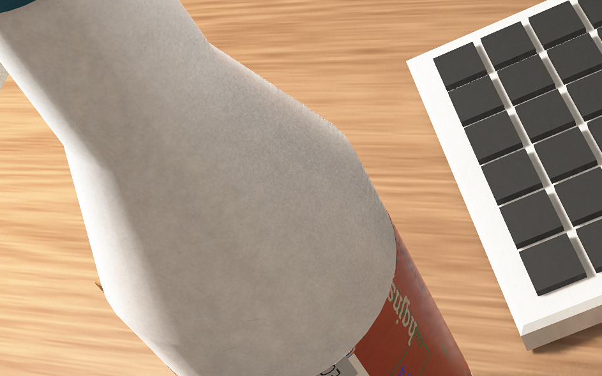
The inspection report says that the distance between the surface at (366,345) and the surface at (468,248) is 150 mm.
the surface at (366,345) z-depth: 225 mm
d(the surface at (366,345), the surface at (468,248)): 150 mm
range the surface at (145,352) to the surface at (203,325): 195 mm
